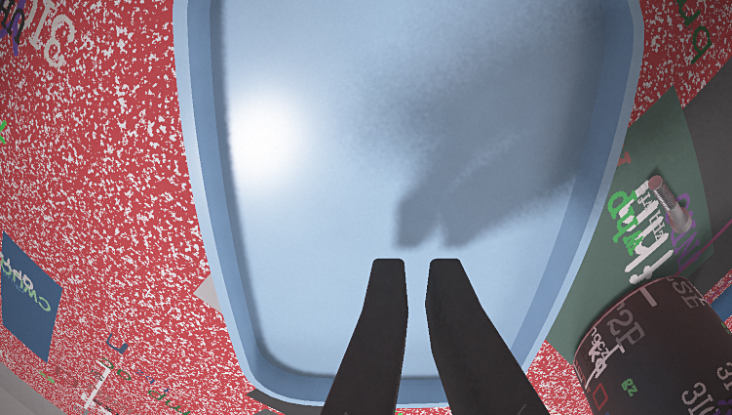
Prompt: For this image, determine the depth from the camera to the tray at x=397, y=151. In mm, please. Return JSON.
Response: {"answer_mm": 92}

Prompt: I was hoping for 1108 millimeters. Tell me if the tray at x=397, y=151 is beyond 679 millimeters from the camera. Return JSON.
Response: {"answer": false}

